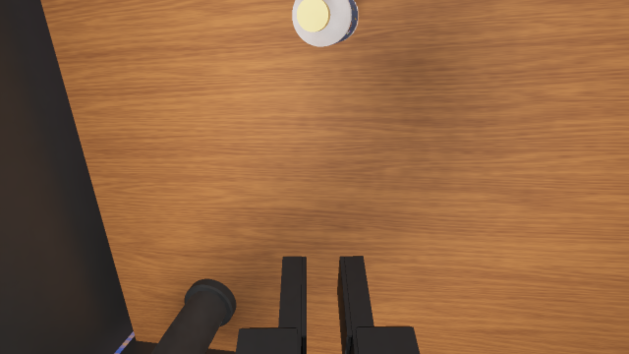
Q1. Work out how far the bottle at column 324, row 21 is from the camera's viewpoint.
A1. 36.5 cm

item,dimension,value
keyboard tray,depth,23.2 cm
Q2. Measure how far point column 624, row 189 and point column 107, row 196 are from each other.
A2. 76.1 cm

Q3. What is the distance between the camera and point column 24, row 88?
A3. 58.4 cm

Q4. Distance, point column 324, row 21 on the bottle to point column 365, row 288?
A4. 30.1 cm

